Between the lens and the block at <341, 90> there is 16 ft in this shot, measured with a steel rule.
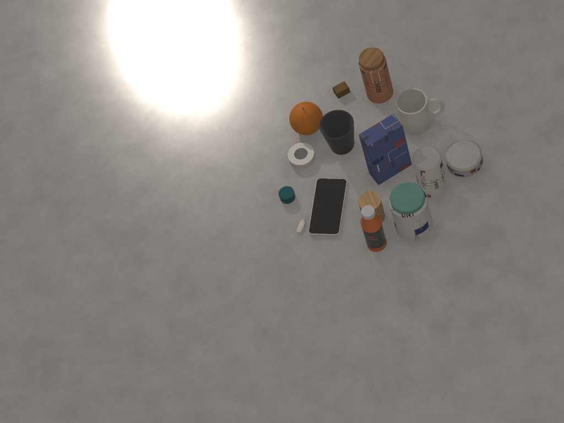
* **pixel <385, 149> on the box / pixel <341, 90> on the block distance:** 1 ft.
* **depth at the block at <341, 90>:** 16 ft.
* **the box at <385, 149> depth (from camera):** 15 ft.
